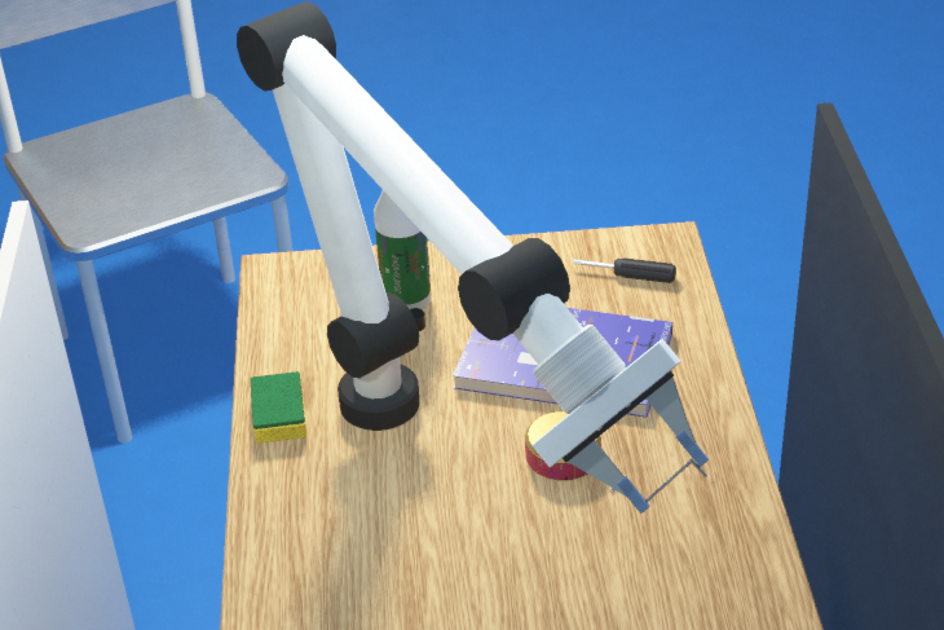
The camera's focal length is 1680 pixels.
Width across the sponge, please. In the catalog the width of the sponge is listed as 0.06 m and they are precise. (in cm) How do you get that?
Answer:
True span: about 6.0 cm (your figure)
So the width is 6.0 cm.
